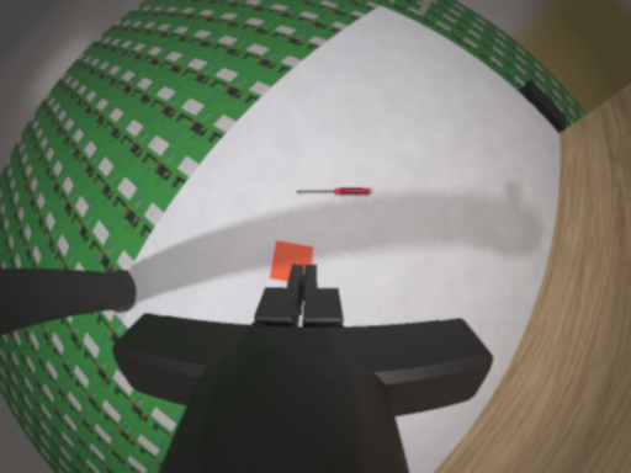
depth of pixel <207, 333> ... 8.3 centimetres
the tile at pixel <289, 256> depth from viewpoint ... 41.6 centimetres
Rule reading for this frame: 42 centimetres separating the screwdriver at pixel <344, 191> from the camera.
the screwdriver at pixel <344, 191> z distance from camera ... 42 centimetres
